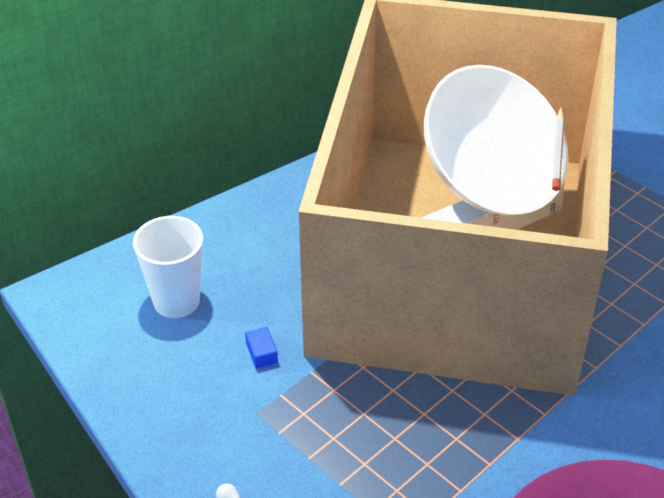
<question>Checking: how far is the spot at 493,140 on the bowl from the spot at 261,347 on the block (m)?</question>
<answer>about 0.37 metres</answer>
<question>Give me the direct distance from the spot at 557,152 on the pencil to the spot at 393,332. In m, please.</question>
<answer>about 0.29 metres</answer>
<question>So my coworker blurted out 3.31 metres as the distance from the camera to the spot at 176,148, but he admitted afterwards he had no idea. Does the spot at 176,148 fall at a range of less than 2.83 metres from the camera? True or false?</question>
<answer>true</answer>
